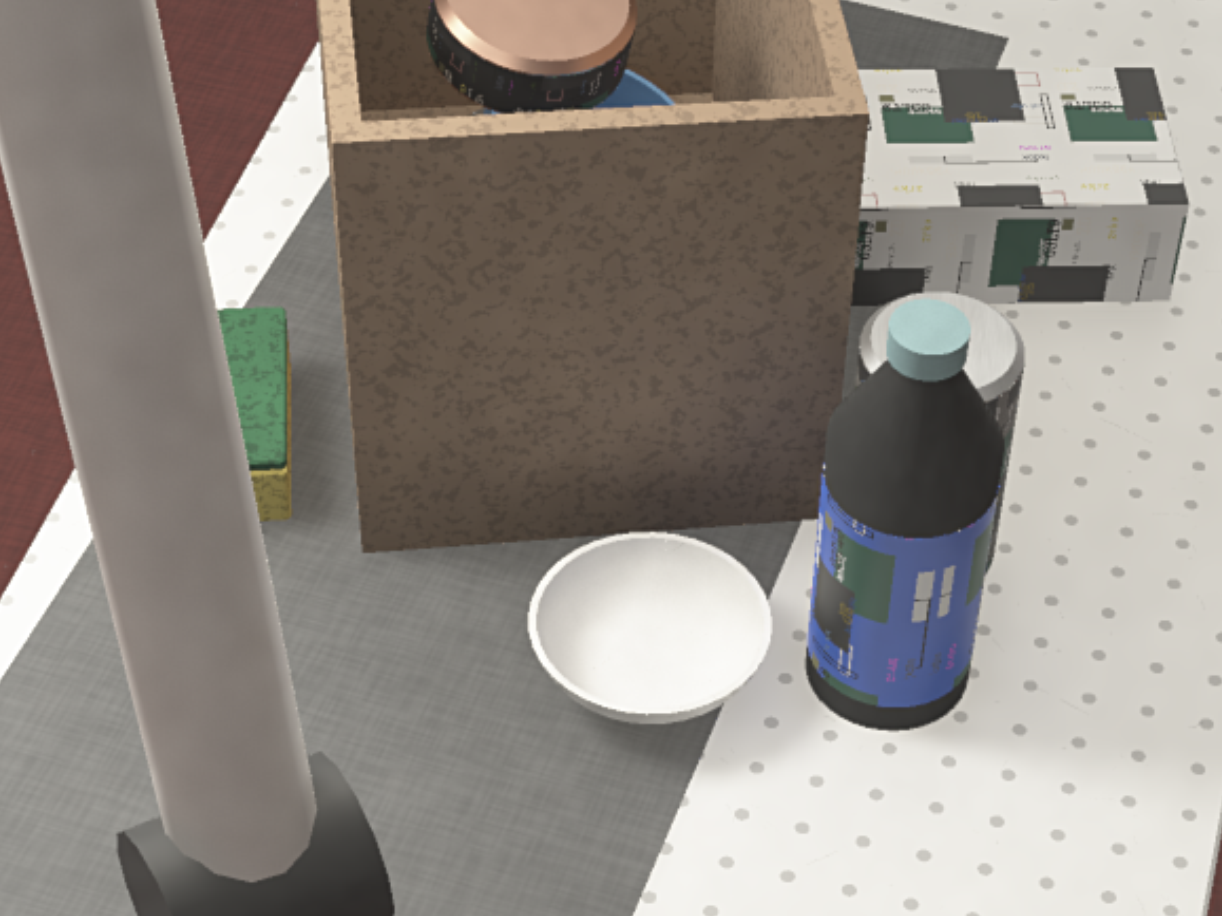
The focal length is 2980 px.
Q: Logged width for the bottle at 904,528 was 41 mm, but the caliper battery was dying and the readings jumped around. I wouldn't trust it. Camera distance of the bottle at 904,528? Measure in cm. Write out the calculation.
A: Actual span ~ 6.4 cm
Endpoints: (823, 502), (989, 527)
Span in pixels = sqrt((989 - 823)**2 + (527 - 502)**2) = 168 px
Depth = focal length * actual span / span in pixels = 2980 * 6.4 / 168 = 113.5 cm
